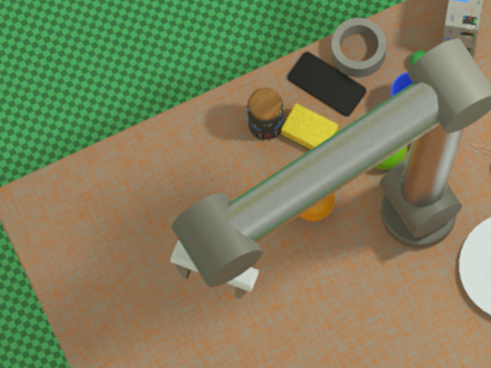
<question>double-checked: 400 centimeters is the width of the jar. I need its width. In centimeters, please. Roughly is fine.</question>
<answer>Roughly 7 centimeters. The 400 centimeters figure must have the wrong number or unit.</answer>
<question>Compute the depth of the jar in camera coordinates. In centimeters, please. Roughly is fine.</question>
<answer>about 537 centimeters</answer>
